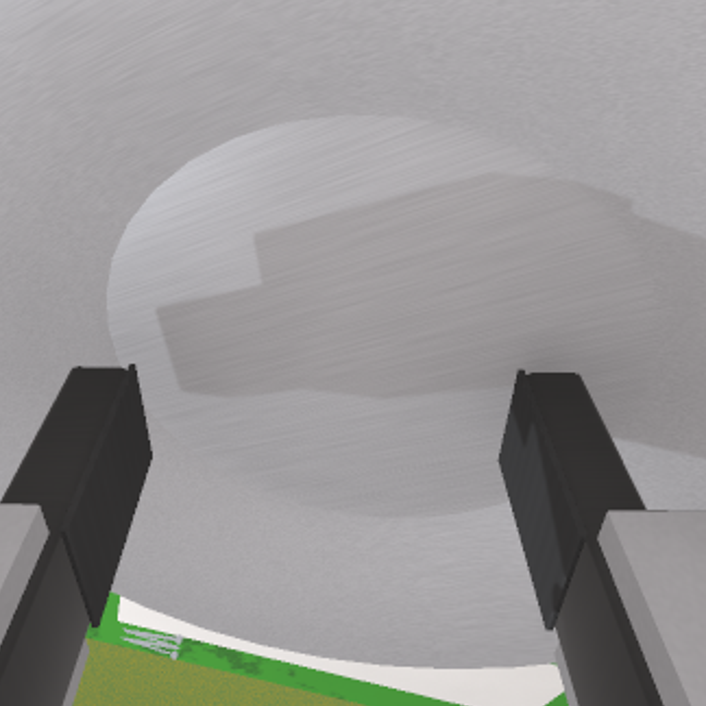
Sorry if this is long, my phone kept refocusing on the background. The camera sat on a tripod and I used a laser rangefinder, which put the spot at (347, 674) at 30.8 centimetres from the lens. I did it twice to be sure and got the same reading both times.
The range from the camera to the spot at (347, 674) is 30.8 centimetres.
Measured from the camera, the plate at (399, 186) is 12.2 centimetres away.
